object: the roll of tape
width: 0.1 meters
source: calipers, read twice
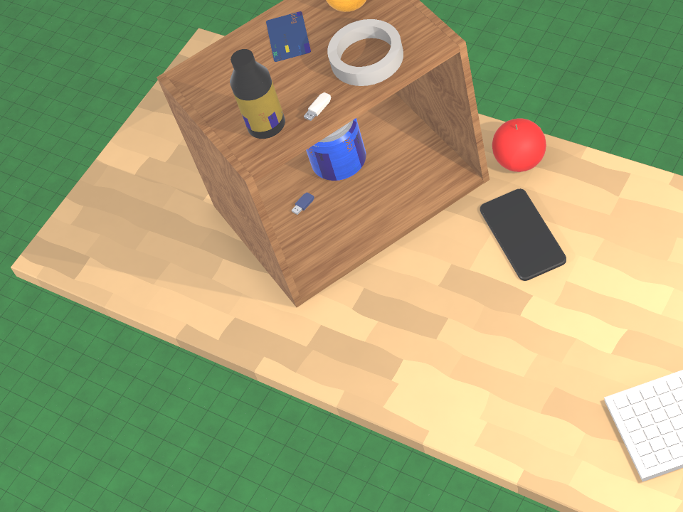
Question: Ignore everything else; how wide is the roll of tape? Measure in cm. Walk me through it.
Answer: Real span ≈ 10.0 cm (given)
So the width is 10.0 cm.
